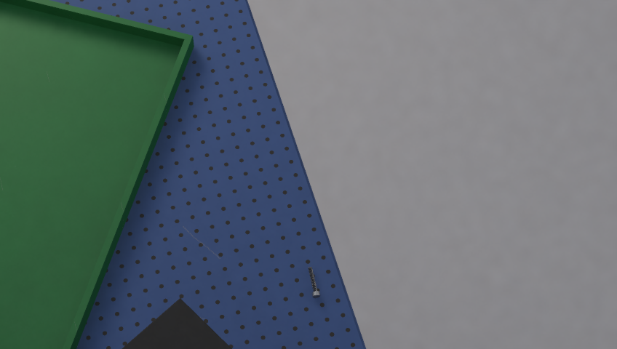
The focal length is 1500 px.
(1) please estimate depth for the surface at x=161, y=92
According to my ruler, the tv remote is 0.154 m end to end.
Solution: About 1.112 m.
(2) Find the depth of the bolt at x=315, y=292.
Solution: About 1.033 m.
